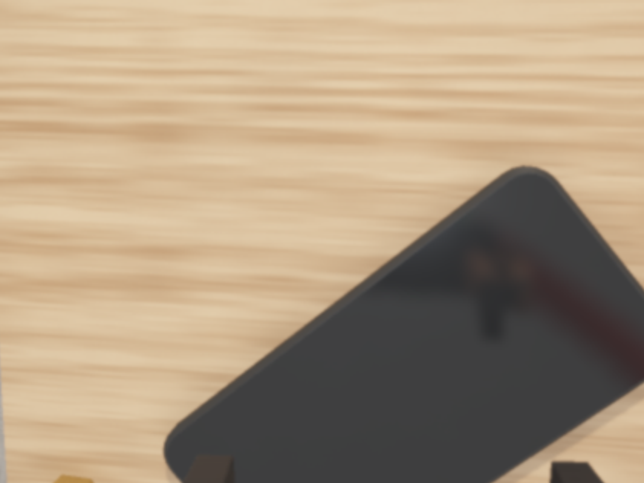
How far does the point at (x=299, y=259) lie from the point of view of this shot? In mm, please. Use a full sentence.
The camera is separated from the point at (x=299, y=259) by 189 mm.

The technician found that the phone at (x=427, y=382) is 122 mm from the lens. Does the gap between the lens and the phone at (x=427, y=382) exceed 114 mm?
Yes.

